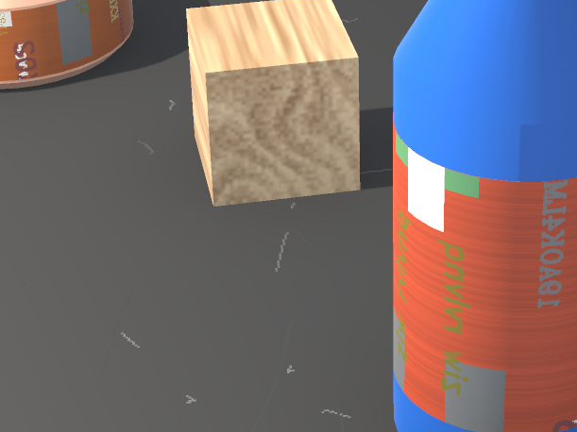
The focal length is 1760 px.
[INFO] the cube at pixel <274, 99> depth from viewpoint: 51.2 centimeters
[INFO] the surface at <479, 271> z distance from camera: 38.5 centimeters
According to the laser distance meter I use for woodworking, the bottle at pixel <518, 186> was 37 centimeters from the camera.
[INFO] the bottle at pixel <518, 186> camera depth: 37 centimeters
